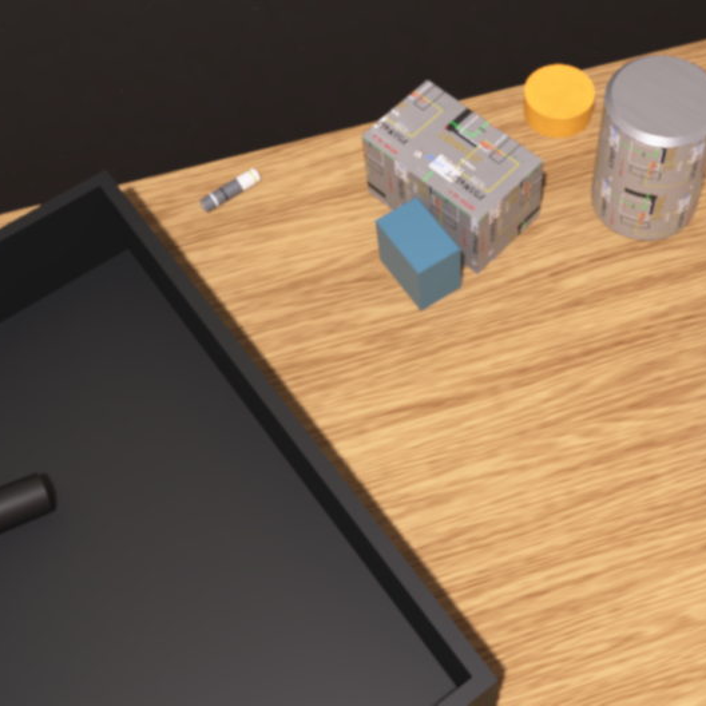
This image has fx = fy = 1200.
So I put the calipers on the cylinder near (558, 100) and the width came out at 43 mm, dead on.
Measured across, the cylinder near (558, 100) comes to 43 mm.
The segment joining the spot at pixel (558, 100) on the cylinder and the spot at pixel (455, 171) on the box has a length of 112 mm.
